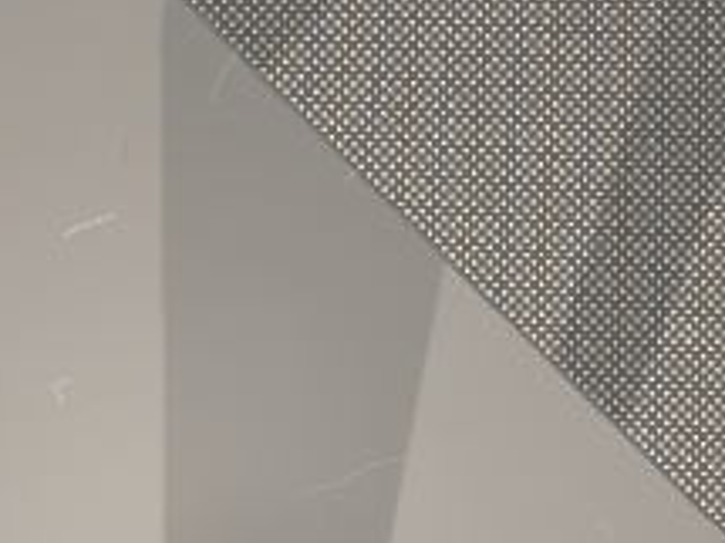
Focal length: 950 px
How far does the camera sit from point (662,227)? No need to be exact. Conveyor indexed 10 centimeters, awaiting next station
roughly 111 centimeters
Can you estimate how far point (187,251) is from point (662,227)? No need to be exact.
roughly 91 centimeters
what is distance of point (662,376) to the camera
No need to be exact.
roughly 109 centimeters
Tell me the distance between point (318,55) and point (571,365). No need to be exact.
roughly 44 centimeters
